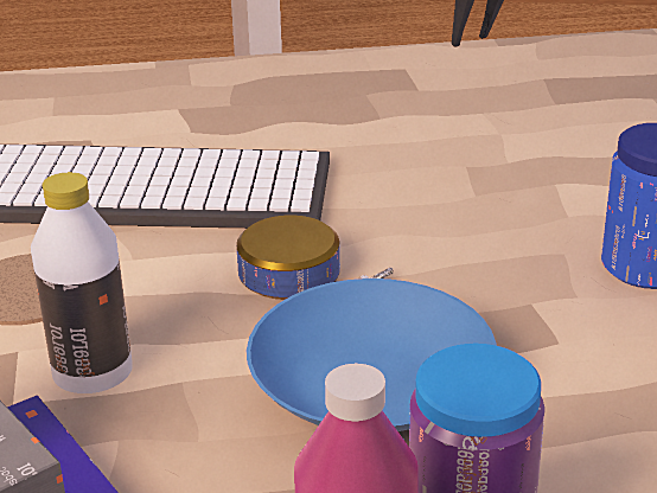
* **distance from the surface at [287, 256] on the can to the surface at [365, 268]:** 0.081 meters
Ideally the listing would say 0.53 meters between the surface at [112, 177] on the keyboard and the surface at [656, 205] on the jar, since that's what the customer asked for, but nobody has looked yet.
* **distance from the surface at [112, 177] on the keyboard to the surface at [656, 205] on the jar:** 0.499 meters
